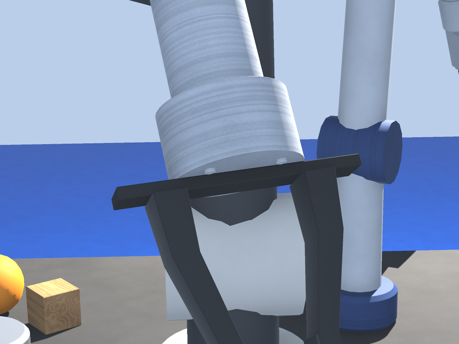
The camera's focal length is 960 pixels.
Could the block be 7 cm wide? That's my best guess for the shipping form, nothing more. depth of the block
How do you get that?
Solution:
Real size ≈ 5.2 cm
Opposite edges: (27, 308), (80, 304)
Size in the image = √((80 − 27)² + (308 − 304)²) = 53 px
Depth = focal length × real size / size in the image = 960 × 5.2 / 53 = 94.2 cm
